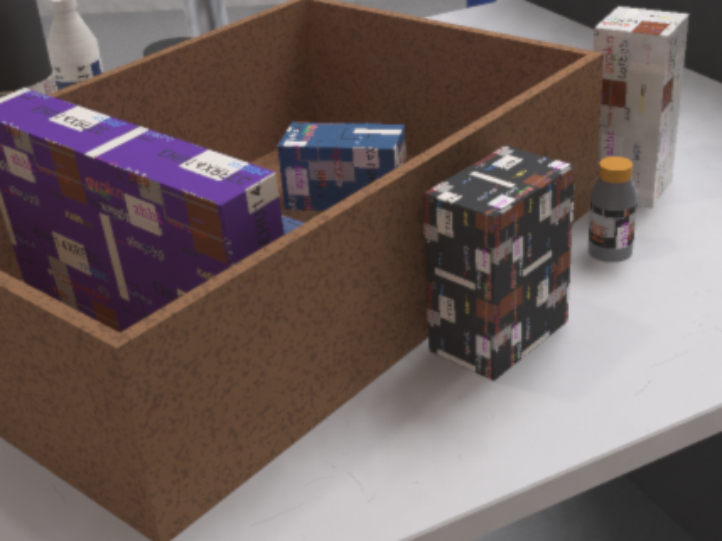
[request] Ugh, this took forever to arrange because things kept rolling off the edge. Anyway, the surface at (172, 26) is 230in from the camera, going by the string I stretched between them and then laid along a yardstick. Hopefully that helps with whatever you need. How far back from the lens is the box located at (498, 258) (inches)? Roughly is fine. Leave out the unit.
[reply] 43
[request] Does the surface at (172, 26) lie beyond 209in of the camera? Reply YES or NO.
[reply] YES
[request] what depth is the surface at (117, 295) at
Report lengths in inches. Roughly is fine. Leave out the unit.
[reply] 48
